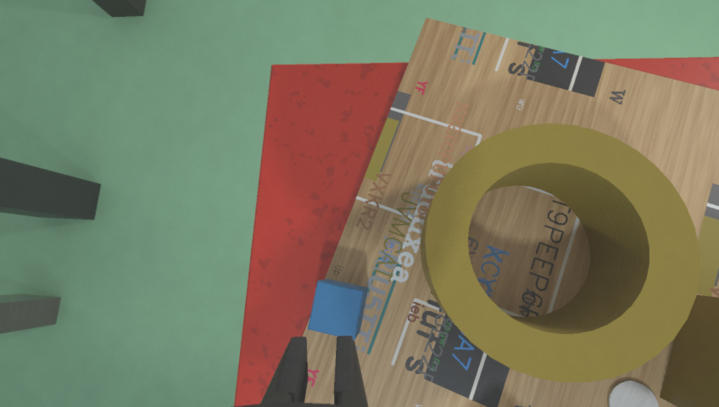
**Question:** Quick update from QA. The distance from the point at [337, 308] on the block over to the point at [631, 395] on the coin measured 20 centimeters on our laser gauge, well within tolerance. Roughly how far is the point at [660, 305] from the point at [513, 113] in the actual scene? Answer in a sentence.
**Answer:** I get 15.7 centimeters.

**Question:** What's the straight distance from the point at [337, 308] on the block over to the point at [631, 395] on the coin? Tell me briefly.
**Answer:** Straight line: 20 centimeters.

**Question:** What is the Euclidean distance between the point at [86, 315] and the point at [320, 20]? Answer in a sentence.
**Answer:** I get 171 centimeters.

